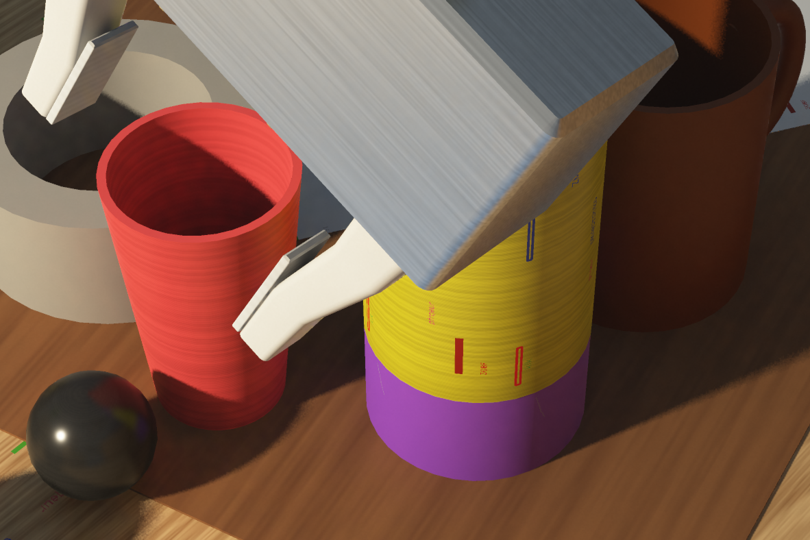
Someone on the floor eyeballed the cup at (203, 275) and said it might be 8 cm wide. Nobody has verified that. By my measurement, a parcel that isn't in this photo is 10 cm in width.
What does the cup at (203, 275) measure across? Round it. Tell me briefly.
Maybe 6 cm.
